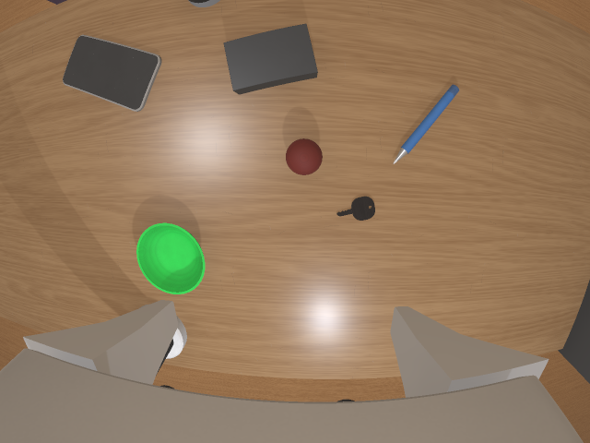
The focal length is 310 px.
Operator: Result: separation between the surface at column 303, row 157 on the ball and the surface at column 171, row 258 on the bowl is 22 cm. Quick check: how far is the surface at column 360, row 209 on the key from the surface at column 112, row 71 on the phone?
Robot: The segment joining the surface at column 360, row 209 on the key and the surface at column 112, row 71 on the phone has a length of 36.4 cm.
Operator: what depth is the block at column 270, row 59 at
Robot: The block at column 270, row 59 has a depth from the camera of 28.8 cm.
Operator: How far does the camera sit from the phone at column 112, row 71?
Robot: Relative to the camera, the phone at column 112, row 71 sits at a depth of 31.2 cm.
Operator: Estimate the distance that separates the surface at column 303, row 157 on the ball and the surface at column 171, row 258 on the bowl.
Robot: The vector from the surface at column 303, row 157 on the ball to the surface at column 171, row 258 on the bowl has a length of 22 cm.
